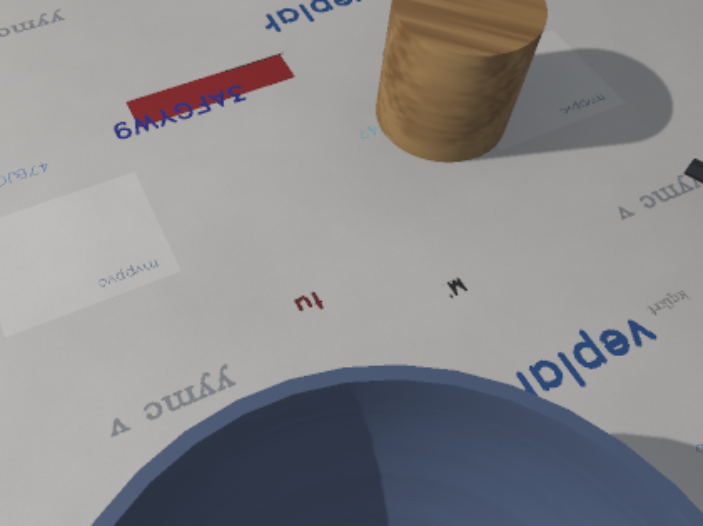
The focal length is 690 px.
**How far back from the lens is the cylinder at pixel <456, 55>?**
Around 0.185 meters

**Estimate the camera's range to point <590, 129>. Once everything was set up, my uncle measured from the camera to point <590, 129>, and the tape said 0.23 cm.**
That 0.23 cm doesn't fit this picture. I'd estimate 0.23 meters.

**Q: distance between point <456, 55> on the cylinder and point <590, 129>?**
Around 0.067 meters

